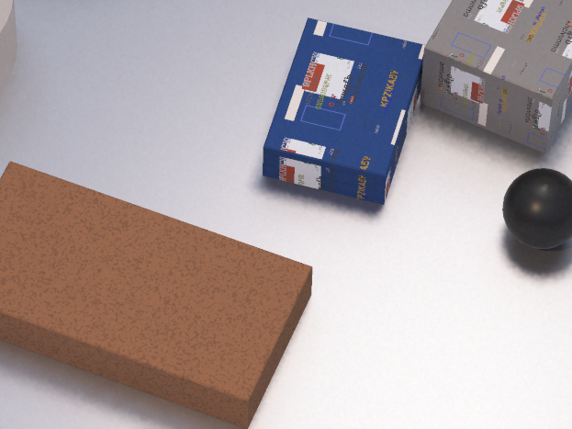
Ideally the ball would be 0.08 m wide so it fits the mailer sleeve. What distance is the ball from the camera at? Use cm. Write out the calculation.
True size ≈ 4.2 cm
Endpoints: (514, 179), (571, 236)
Size in the image = √((571 - 514)² + (236 - 179)²) = 81 px
Focal length ≈ 3670 px
Distance from the camera = focal length · true size / size in the image = 3670 · 4.2 / 81 = 190.3 cm
